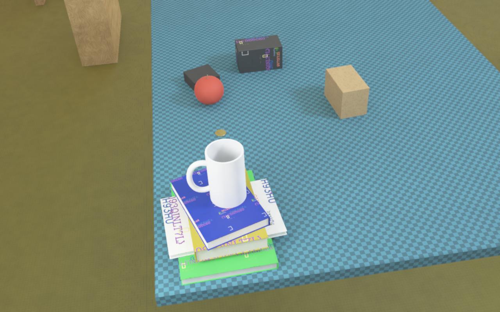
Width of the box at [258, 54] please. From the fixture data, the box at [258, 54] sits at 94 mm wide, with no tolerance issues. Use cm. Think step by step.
Real span = 9.4 cm (as stated)
No estimate is needed, so the answer is 9.4 cm.
